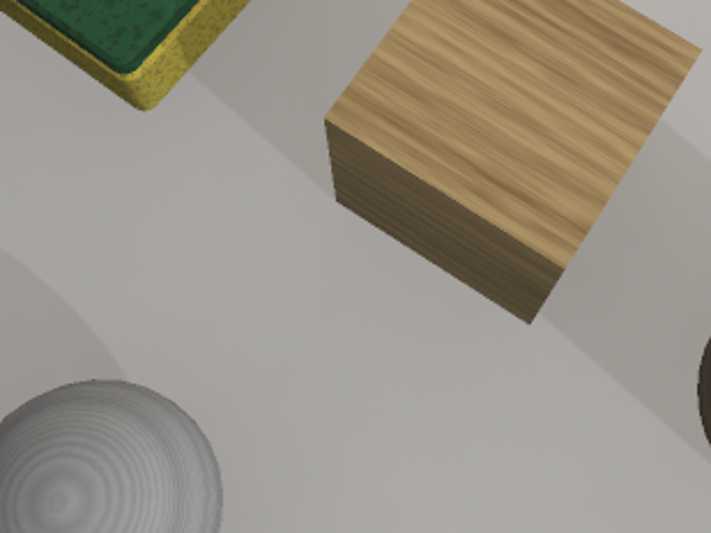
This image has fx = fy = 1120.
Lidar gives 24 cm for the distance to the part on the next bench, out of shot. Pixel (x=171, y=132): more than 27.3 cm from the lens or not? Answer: nope
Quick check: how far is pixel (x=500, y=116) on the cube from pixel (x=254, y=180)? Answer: approximately 6.2 cm
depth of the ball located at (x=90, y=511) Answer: approximately 16.7 cm
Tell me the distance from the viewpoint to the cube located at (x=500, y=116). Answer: approximately 17.4 cm
